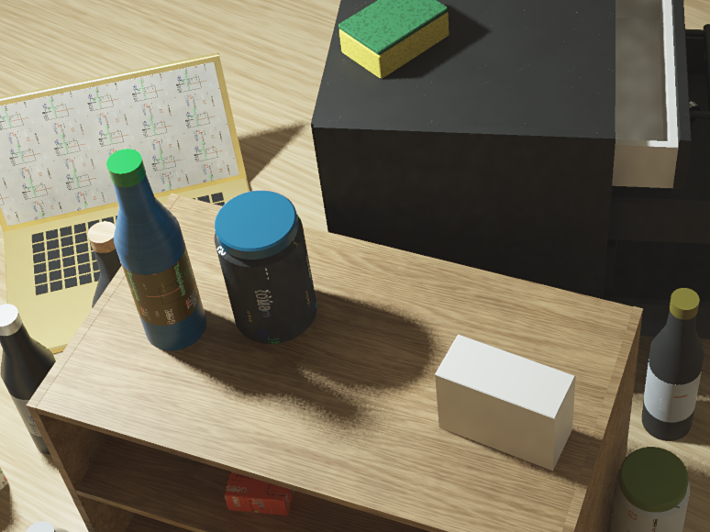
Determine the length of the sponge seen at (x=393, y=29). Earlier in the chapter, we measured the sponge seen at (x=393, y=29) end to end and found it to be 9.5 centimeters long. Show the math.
Physical span = 9.5 cm (given)
So the length is 9.5 cm.
